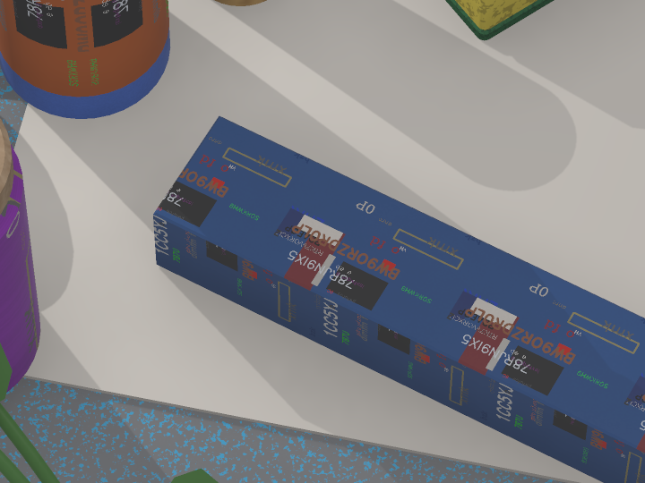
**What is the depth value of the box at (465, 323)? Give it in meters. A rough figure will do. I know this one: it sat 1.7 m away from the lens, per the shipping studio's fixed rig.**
1.7 m

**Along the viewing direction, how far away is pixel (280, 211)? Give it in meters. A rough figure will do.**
Around 1.7 m

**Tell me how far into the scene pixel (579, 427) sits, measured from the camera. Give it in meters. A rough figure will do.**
Around 1.7 m

